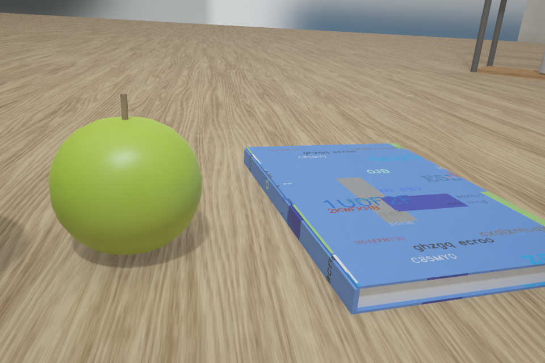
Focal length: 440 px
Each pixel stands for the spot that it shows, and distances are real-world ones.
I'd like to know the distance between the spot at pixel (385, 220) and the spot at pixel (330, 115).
The vector from the spot at pixel (385, 220) to the spot at pixel (330, 115) has a length of 0.288 m.
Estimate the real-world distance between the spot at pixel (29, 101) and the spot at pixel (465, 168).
The segment joining the spot at pixel (29, 101) and the spot at pixel (465, 168) has a length of 0.424 m.
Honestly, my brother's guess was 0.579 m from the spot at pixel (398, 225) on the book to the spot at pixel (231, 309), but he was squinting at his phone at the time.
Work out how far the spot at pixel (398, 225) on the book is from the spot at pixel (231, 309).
From the spot at pixel (398, 225) on the book to the spot at pixel (231, 309) it is 0.088 m.
